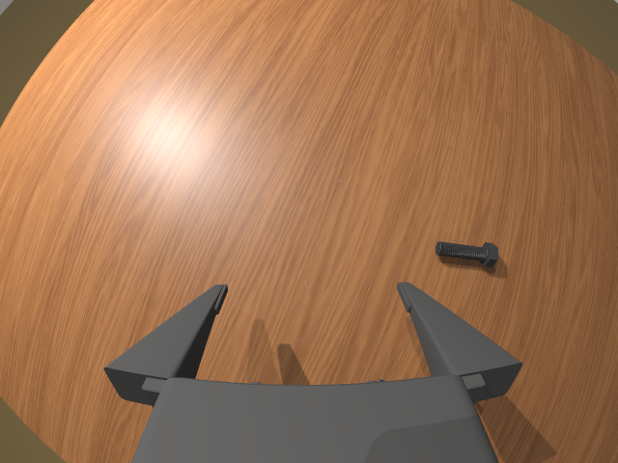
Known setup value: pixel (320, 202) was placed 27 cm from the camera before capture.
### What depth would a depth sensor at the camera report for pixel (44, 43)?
around 172.6 cm

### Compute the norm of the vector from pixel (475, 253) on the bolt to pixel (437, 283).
around 4.3 cm

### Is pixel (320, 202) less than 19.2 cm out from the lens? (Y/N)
N

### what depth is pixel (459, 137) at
around 28.5 cm

